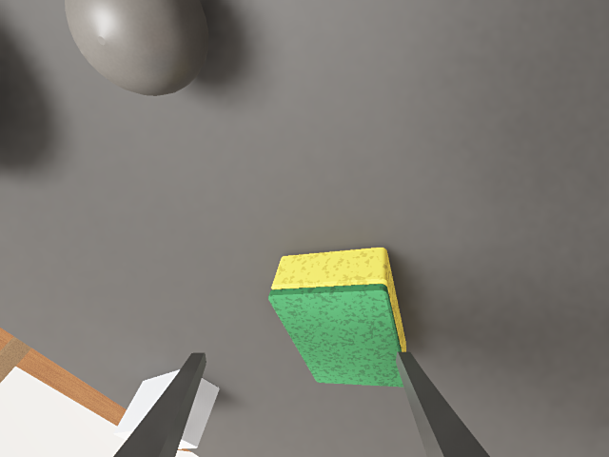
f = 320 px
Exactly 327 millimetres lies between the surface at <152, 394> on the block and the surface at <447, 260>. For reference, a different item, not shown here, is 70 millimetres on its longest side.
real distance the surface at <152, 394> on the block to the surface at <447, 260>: 327 millimetres.
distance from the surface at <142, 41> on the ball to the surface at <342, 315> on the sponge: 137 millimetres.
